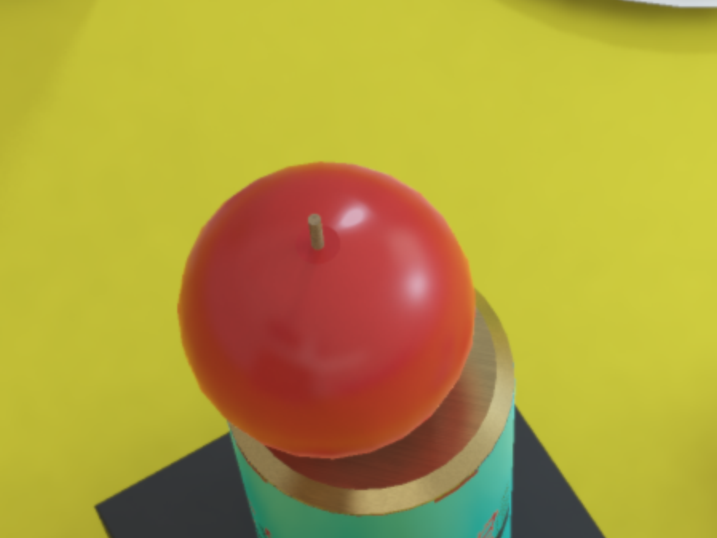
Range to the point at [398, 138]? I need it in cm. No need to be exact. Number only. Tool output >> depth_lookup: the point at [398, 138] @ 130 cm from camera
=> 130
